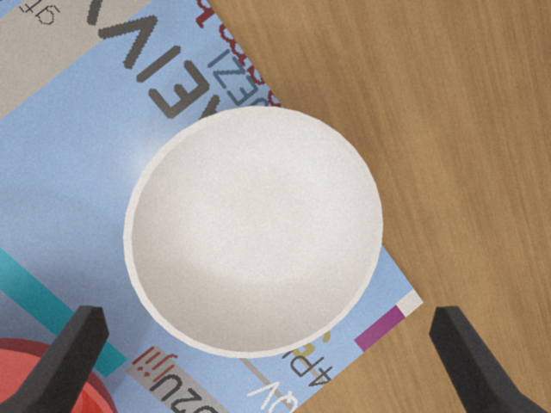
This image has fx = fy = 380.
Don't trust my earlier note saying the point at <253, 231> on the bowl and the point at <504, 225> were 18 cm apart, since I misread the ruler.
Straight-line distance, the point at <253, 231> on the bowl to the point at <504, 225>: 14.7 cm.
